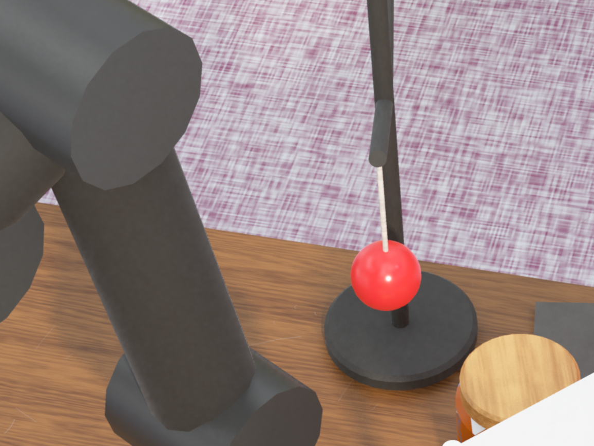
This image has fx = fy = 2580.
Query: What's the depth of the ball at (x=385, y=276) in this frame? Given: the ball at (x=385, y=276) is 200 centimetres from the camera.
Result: The camera is 200 centimetres from the ball at (x=385, y=276).
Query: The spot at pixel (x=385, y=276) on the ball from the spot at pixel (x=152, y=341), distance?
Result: I get 31.2 centimetres.
